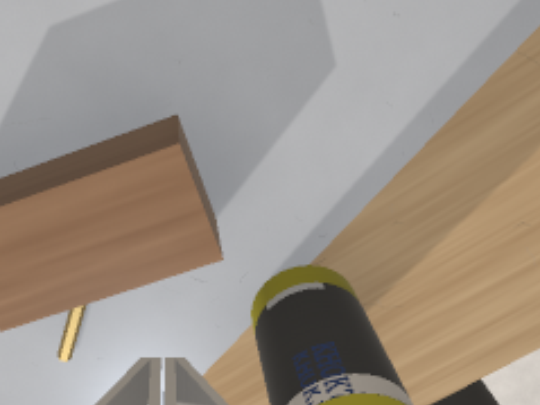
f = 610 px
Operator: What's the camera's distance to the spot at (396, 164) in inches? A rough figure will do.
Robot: About 10 inches
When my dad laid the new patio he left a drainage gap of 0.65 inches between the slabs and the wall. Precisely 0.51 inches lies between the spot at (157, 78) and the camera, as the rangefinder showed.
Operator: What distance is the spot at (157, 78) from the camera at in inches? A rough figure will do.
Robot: Roughly 9 inches. The 0.51 inches figure must have the wrong number or unit.
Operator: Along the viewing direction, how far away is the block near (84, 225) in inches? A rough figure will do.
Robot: About 8 inches
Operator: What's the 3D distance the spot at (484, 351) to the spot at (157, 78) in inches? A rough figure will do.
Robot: About 8 inches
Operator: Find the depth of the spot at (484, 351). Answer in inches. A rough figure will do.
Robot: About 12 inches
